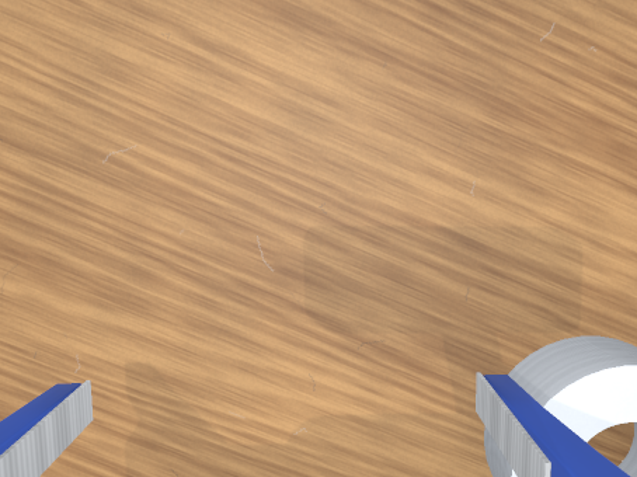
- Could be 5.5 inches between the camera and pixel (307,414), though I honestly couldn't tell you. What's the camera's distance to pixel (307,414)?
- 5.1 inches
